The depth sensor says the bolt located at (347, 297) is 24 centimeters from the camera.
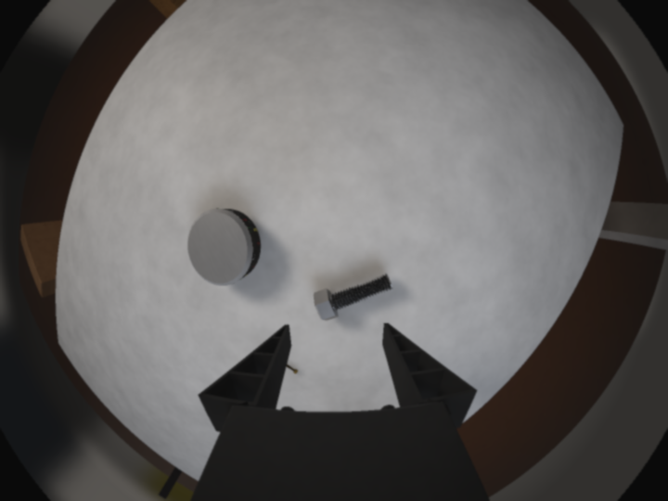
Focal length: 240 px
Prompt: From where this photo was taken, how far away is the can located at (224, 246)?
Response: 22.4 centimeters

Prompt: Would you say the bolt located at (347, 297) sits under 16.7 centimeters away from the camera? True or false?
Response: false

